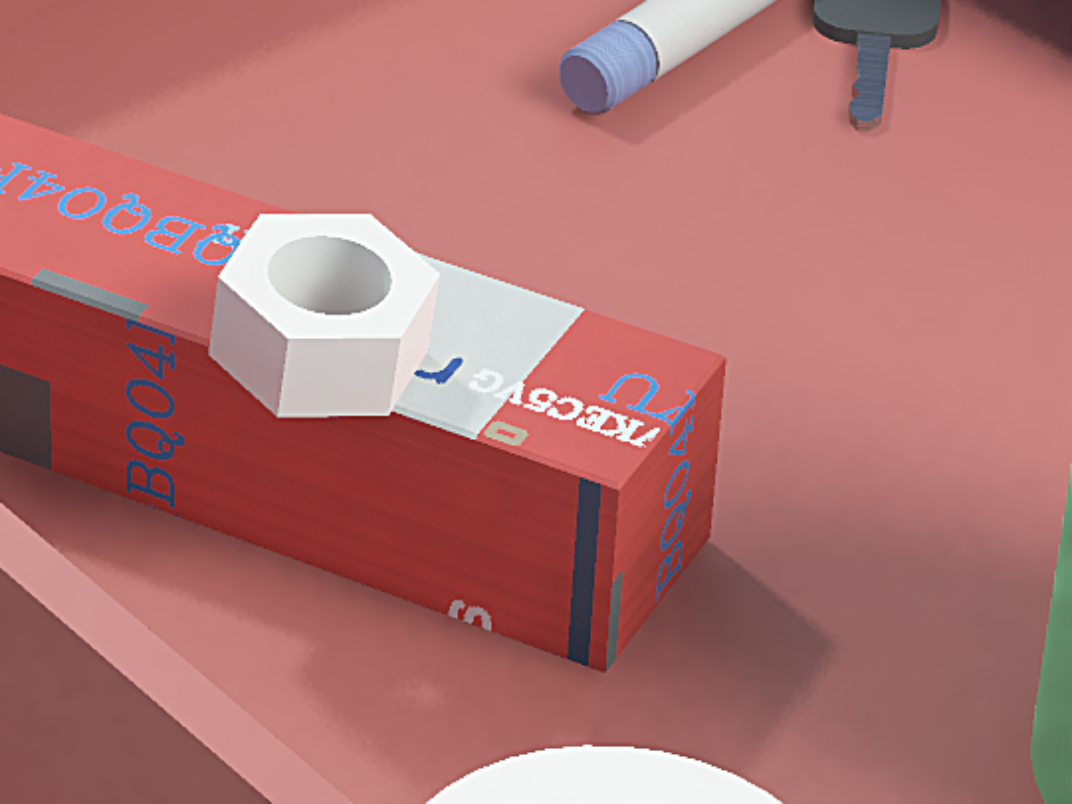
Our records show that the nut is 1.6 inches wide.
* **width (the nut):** 1.6 inches
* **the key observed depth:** 42.4 inches
